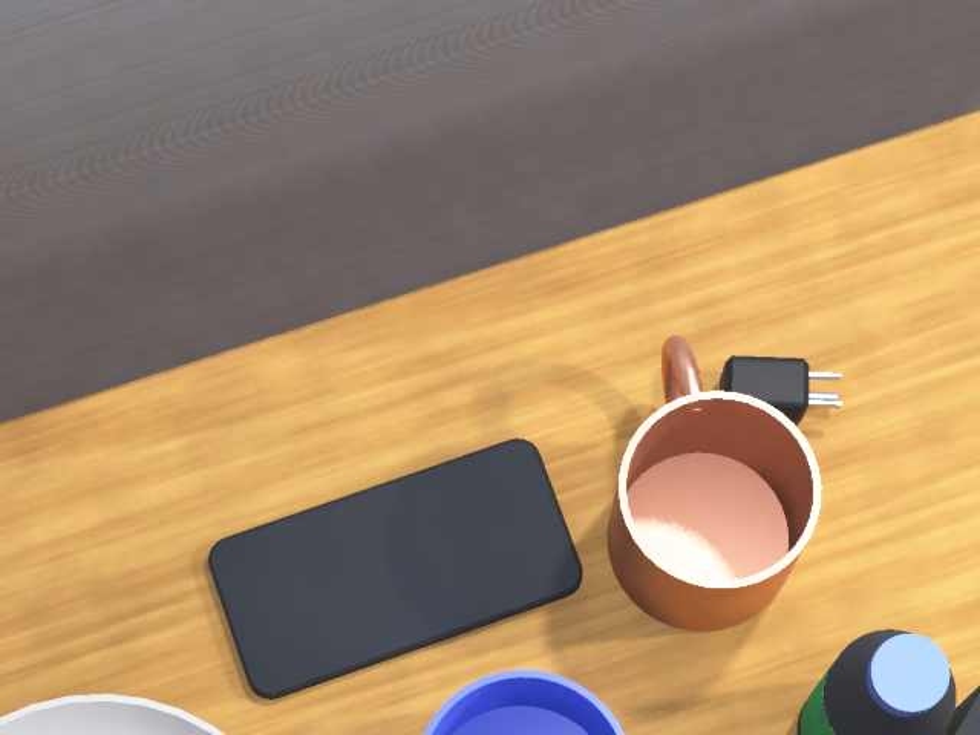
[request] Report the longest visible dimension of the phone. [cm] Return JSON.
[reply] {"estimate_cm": 15.3}
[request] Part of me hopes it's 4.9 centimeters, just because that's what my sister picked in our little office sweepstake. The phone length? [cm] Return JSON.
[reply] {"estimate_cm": 15.3}
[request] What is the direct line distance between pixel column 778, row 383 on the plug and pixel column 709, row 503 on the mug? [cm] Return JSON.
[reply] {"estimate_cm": 6.2}
